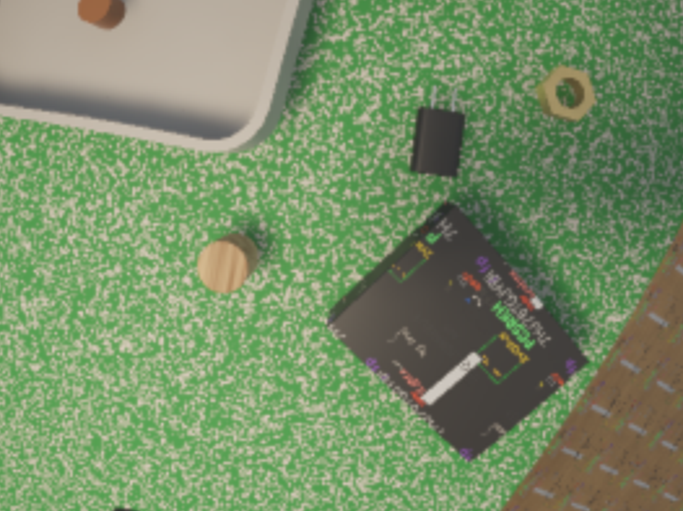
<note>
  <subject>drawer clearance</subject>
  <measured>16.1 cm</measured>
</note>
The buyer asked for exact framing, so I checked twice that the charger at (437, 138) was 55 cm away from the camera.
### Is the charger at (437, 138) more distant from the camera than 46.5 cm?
yes

